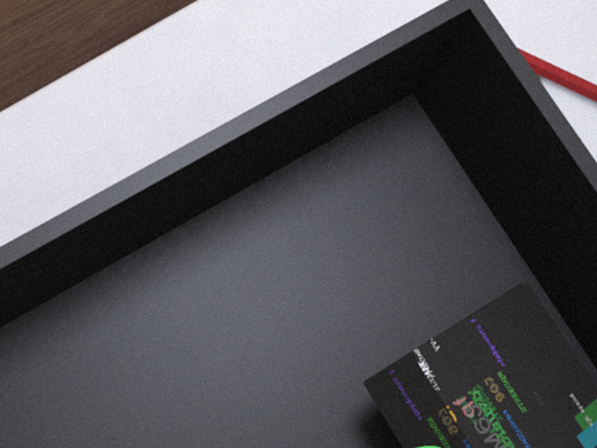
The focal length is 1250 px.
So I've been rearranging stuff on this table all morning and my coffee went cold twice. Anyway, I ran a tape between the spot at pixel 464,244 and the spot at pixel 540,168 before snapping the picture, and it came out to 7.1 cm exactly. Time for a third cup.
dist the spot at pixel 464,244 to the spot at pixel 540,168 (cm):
7.1
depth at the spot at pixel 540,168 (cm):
49.9
